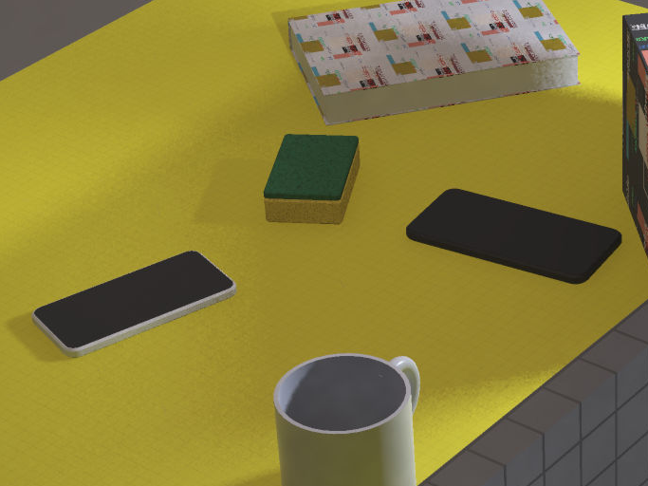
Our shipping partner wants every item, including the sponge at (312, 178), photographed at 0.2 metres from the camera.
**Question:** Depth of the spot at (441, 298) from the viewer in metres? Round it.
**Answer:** 1.7 metres

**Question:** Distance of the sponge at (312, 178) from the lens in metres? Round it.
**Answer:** 1.8 metres

